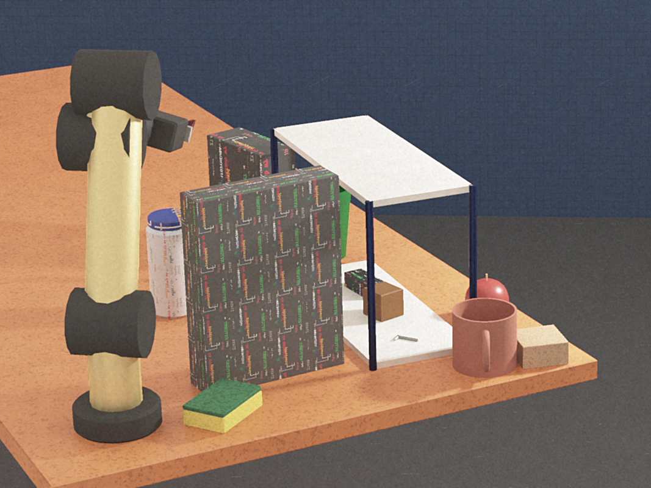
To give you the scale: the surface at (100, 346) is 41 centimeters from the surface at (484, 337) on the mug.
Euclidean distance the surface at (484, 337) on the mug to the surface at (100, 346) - 41 centimeters
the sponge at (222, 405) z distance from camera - 203 centimeters
